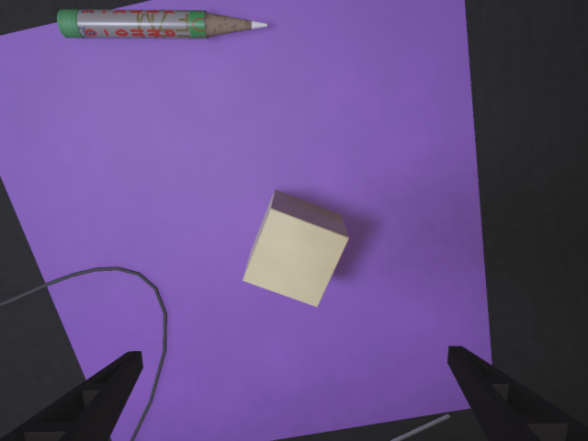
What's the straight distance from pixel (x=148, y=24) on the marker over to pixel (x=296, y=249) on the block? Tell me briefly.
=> About 18.1 centimetres apart.
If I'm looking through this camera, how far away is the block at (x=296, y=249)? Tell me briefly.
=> Around 28.7 centimetres.
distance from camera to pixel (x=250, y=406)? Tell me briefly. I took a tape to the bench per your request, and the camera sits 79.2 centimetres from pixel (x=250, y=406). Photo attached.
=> Depth: 79.2 centimetres.
